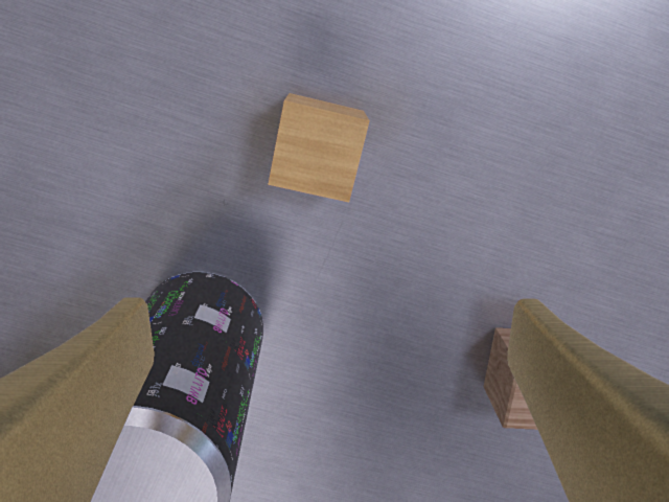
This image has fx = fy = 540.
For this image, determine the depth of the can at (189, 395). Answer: around 0.192 metres
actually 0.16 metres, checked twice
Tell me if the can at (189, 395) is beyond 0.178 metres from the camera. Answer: no
